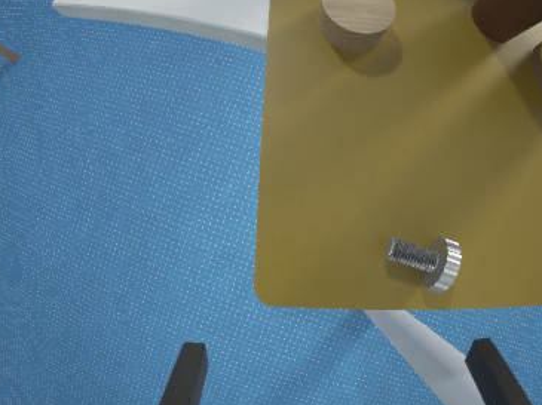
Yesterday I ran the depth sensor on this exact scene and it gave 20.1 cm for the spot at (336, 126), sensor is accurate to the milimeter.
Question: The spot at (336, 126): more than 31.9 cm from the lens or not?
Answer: No

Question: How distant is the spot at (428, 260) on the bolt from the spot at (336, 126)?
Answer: 9.5 cm

